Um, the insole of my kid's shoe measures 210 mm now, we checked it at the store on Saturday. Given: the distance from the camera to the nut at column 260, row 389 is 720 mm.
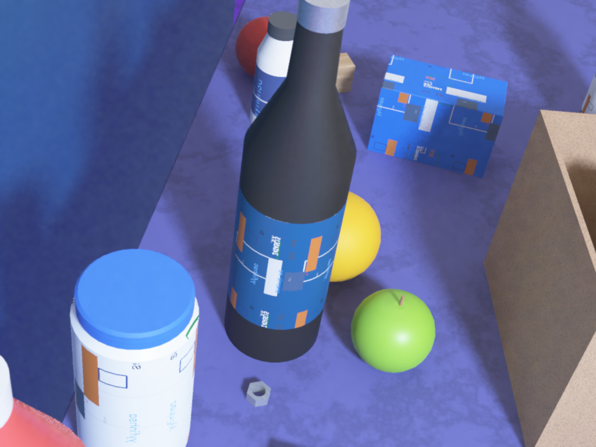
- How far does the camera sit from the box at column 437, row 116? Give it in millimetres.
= 902
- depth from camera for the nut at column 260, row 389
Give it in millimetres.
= 720
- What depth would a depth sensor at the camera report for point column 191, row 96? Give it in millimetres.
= 1767
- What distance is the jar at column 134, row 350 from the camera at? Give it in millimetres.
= 564
